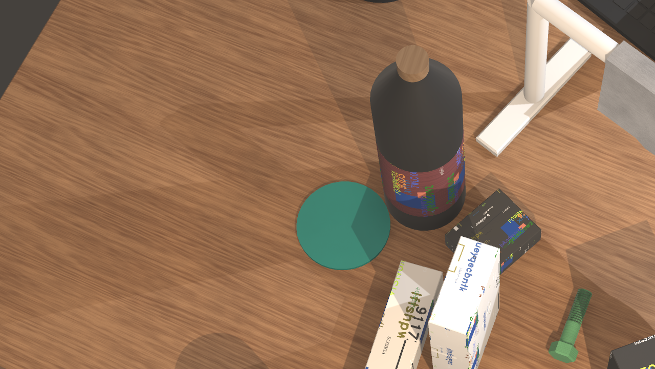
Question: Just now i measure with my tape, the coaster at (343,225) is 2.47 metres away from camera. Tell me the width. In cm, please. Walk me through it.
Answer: Depth ≈ 247.0 cm (given)
Edges: (297, 225), (390, 225)
Apparent size = 390 − 297 = 93 px
Focal length ≈ 1690 px
Actual size = depth × apparent size ÷ focal length = 247.0 × 93 ÷ 1690 = 13.6 cm
